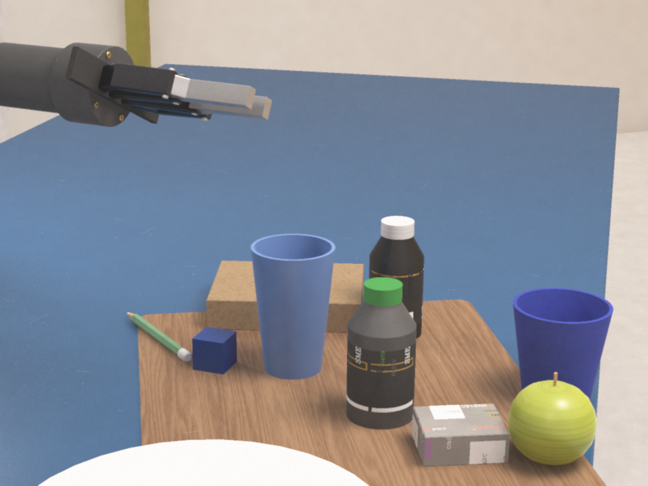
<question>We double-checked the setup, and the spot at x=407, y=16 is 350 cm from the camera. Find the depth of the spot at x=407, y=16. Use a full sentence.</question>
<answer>The spot at x=407, y=16 sits 350 cm from the camera.</answer>
